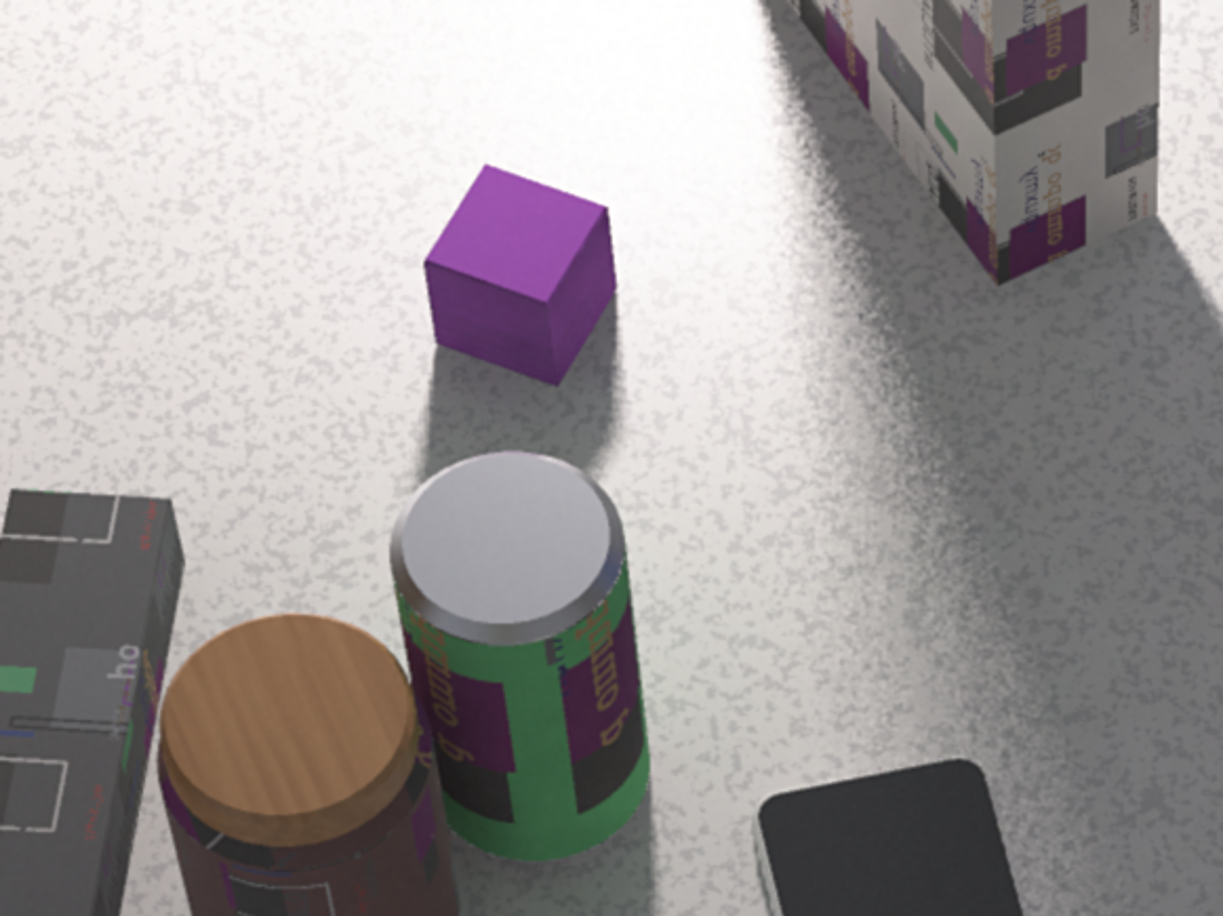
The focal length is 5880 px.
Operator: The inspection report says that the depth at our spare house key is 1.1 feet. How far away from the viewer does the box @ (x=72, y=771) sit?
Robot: Looks like 5.6 feet.
